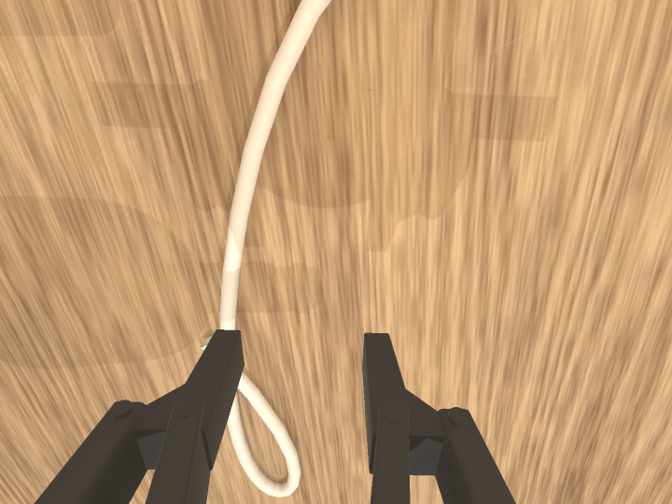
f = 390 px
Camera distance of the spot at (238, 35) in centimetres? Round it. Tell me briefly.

The depth at the spot at (238, 35) is 12 cm.

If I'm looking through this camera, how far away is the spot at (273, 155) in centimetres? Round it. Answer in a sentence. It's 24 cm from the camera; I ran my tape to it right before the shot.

The distance between the lens and the spot at (273, 155) is 24 cm.

